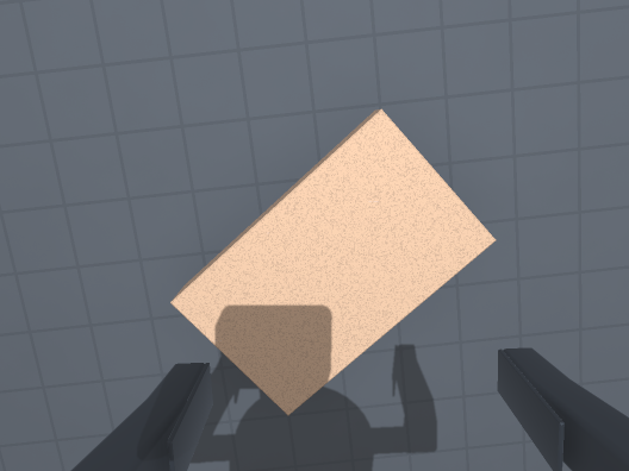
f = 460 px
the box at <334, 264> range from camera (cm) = 25.5
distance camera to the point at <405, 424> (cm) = 31.3
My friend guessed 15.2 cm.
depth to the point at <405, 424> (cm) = 31.3
